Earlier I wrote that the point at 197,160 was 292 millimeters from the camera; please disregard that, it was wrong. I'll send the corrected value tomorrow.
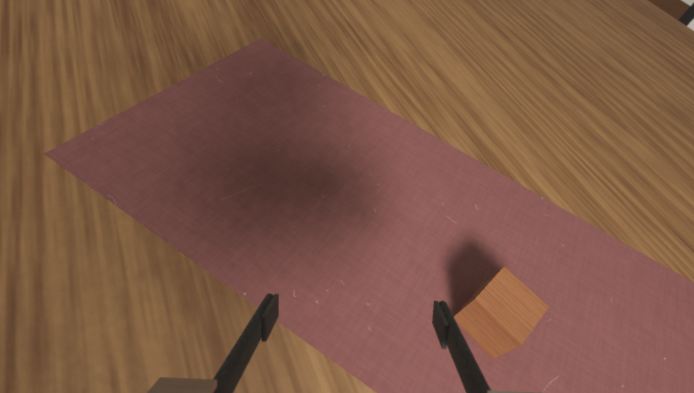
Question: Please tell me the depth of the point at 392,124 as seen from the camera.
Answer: 322 millimeters

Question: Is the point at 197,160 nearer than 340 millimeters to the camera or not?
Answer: yes

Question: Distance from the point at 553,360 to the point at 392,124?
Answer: 213 millimeters

